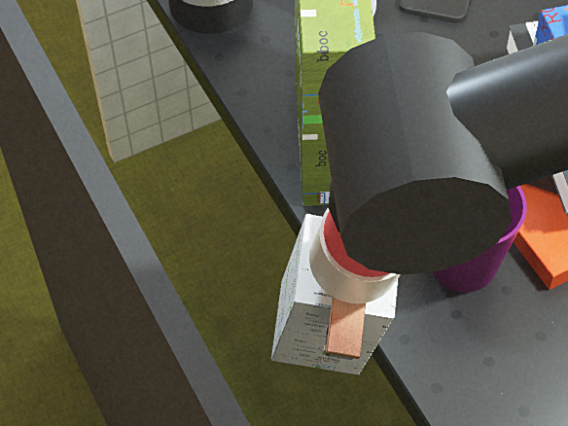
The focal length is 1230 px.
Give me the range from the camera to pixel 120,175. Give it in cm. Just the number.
192.9
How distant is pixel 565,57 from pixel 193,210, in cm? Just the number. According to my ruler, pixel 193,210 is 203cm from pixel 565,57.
203
